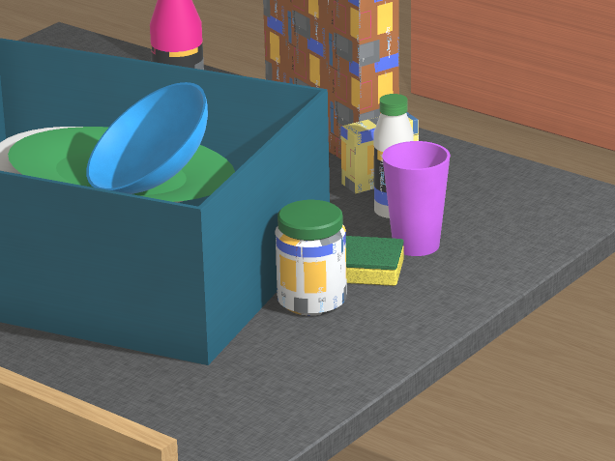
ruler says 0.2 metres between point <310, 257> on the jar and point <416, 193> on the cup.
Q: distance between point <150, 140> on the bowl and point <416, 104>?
2.72 metres
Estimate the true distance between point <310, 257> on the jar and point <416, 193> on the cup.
0.2 metres
